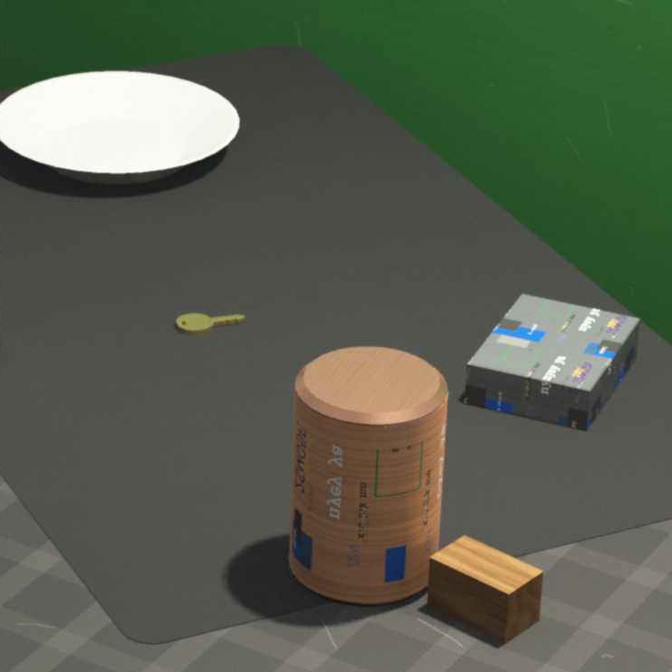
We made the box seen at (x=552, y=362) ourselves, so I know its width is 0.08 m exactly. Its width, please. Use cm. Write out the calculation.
Actual span = 8.0 cm (your figure)
There's nothing to calculate: the width is 8.0 cm.
